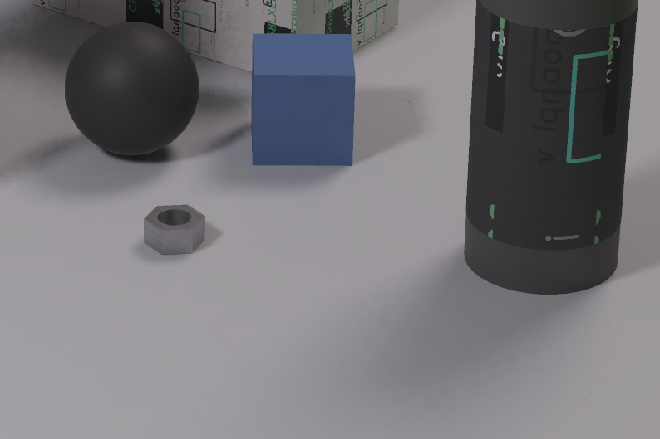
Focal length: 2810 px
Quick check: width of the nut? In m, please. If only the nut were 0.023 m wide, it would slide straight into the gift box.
0.018
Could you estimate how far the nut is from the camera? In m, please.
0.843
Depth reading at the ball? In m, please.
0.88
